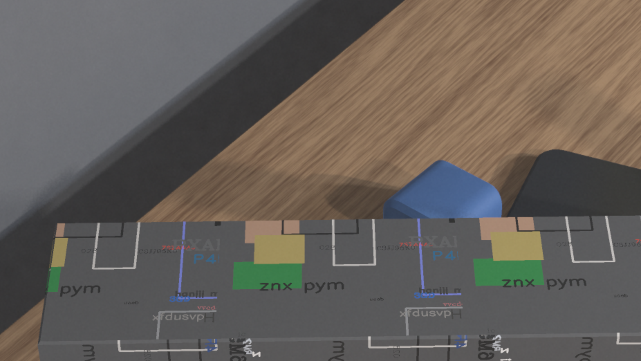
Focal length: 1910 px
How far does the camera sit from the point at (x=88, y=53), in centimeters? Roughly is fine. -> 93 centimetres.
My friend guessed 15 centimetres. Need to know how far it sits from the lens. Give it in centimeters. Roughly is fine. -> 93 centimetres.
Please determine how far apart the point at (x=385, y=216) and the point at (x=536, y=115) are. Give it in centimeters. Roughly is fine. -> 12 centimetres.
